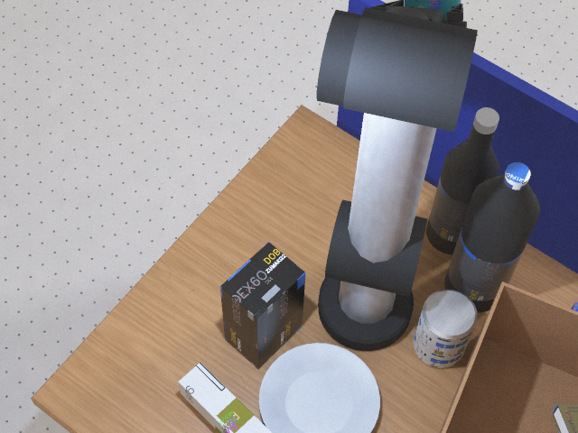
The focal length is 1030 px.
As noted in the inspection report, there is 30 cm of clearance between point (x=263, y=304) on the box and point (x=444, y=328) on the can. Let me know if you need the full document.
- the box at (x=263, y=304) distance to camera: 158 cm
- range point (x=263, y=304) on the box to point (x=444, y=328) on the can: 30 cm
